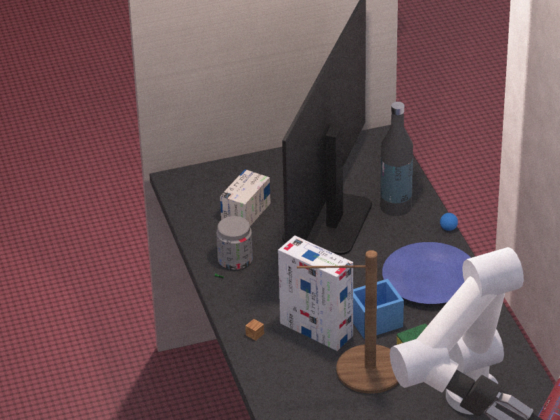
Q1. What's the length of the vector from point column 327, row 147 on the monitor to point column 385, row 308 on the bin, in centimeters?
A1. about 42 centimeters

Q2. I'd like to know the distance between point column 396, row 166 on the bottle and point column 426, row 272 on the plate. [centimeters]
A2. about 27 centimeters

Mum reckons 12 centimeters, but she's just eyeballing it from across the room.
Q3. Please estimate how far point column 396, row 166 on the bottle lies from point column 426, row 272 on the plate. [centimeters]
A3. about 27 centimeters

